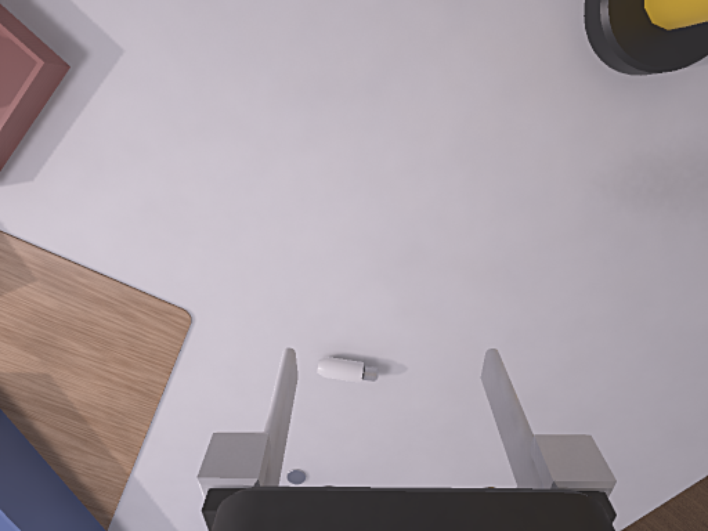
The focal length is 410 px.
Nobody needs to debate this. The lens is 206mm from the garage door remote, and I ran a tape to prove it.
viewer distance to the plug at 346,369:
344mm
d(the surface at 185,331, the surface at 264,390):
88mm
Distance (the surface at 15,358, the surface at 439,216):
388mm
